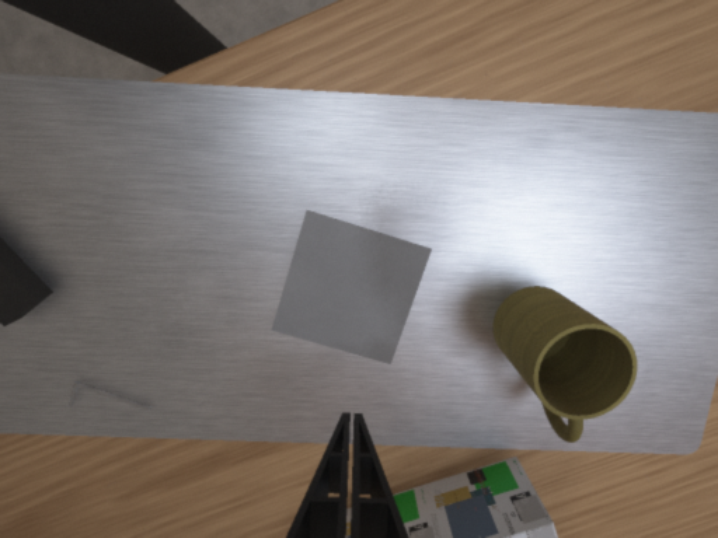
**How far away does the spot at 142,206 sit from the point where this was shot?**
about 35.9 cm

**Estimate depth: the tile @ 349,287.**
about 37.5 cm

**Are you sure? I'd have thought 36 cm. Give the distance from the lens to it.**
about 37.5 cm

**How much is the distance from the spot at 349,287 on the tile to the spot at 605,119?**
about 22.9 cm

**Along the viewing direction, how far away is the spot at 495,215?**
about 36.6 cm

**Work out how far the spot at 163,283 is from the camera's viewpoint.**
about 37.3 cm

